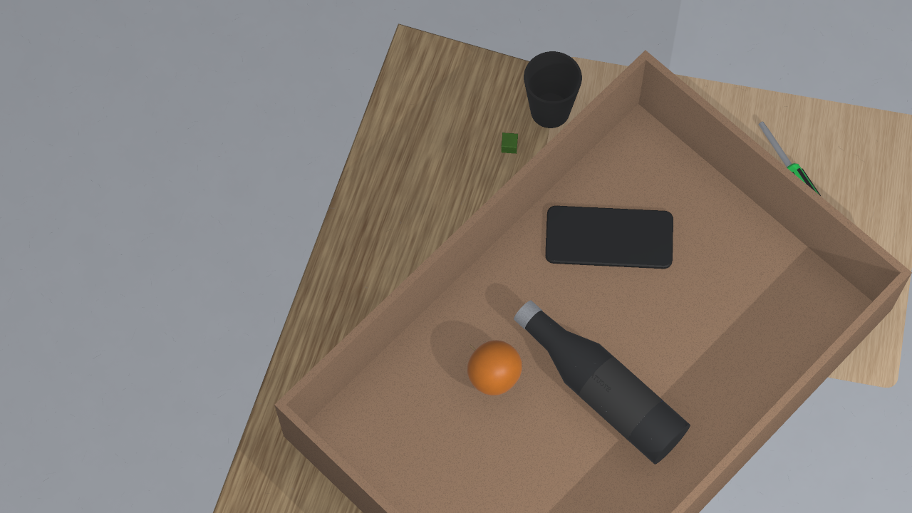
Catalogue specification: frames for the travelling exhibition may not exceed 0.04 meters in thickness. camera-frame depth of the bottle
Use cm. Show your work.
Physical size ≈ 5.9 cm
Edge pixels: (580, 397), (615, 357)
Size in the image = √((615 − 580)² + (397 − 357)²) = 53 px
Focal length ≈ 2060 px
Distance from the camera = focal length × physical size ÷ size in the image = 2060 × 5.9 ÷ 53 = 229.3 cm
